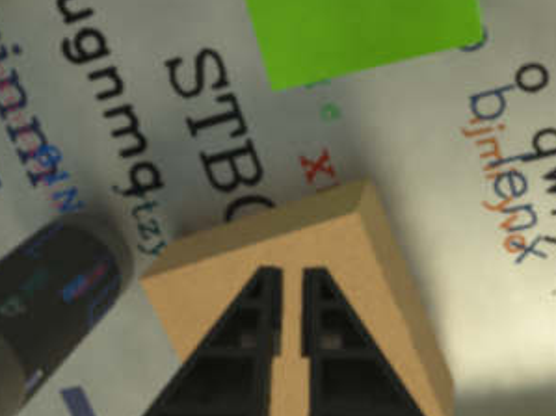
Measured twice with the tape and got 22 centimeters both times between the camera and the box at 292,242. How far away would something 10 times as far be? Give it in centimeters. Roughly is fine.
220 centimeters
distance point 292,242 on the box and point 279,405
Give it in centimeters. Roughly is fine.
about 6 centimeters
